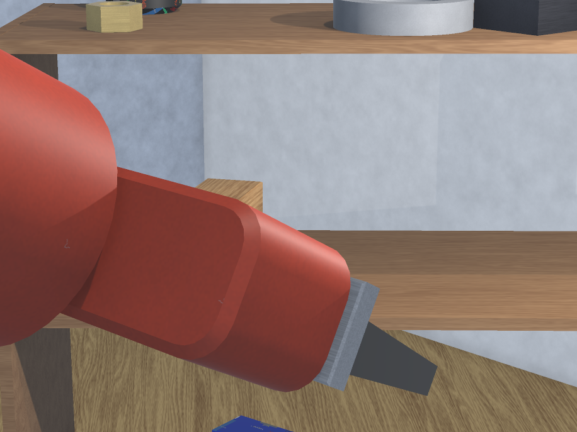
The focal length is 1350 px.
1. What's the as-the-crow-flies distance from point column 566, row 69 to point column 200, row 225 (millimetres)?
approximately 2981 mm
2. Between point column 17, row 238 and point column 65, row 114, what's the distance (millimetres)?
approximately 25 mm
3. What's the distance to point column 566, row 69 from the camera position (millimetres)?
approximately 3115 mm
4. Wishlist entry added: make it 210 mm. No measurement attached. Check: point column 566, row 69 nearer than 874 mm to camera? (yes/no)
no
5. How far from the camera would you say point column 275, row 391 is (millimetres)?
approximately 3232 mm
